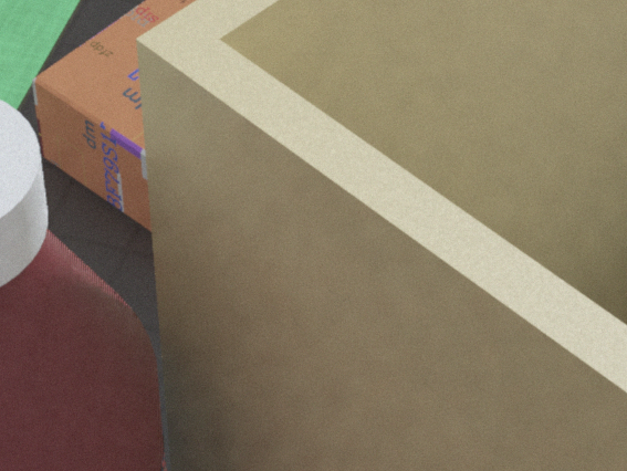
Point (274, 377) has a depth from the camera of 35.7 cm.
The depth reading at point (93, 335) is 34.1 cm.
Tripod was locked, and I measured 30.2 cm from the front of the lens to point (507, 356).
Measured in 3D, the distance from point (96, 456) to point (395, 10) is 8.5 cm.
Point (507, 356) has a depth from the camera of 30.2 cm.
